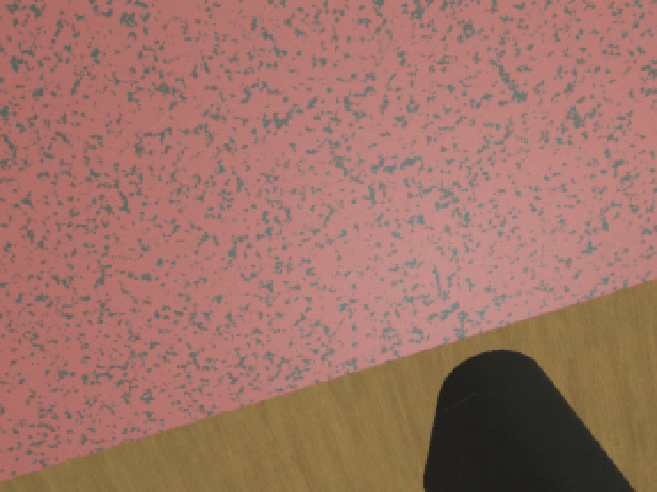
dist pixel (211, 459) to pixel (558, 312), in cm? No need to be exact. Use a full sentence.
The direct distance between pixel (211, 459) and pixel (558, 312) works out to 69 cm.
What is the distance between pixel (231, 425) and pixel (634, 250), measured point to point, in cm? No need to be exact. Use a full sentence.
The segment joining pixel (231, 425) and pixel (634, 250) has a length of 120 cm.
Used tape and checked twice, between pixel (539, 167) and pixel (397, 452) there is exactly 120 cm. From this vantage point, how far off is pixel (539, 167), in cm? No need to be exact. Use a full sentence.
The range from the camera to pixel (539, 167) is 34 cm.
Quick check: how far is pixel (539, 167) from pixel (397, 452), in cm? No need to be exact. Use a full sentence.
In the real scene, pixel (539, 167) and pixel (397, 452) are separated by 120 cm, point to point.
